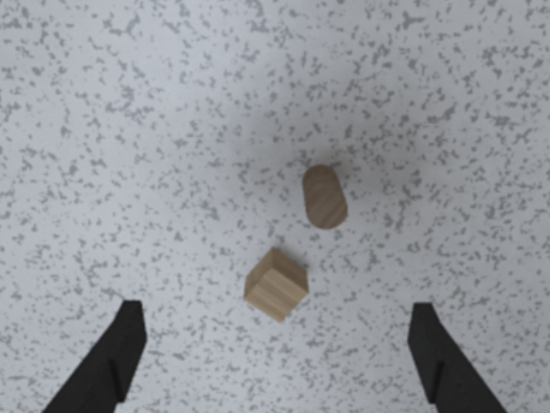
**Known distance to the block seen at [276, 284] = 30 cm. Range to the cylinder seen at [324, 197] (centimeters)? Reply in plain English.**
The camera sees the cylinder seen at [324, 197] at a depth of 25.9 cm.

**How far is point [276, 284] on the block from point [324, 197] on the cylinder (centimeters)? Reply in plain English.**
The vector from point [276, 284] on the block to point [324, 197] on the cylinder has a length of 7.2 cm.

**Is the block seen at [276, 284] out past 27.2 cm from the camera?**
Yes

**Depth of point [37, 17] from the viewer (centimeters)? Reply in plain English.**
The depth of point [37, 17] is 27.6 cm.

